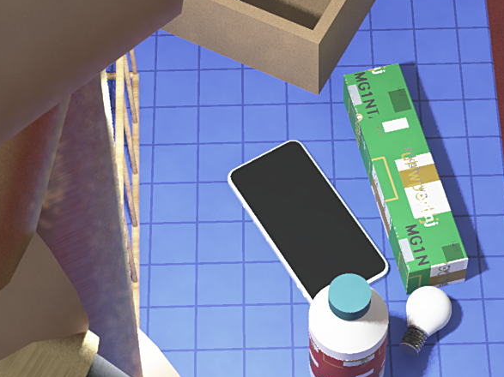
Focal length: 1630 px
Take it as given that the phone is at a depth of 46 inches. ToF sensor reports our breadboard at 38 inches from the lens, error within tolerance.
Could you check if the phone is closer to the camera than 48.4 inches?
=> yes
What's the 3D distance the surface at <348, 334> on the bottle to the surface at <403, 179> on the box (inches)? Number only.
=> 6.3
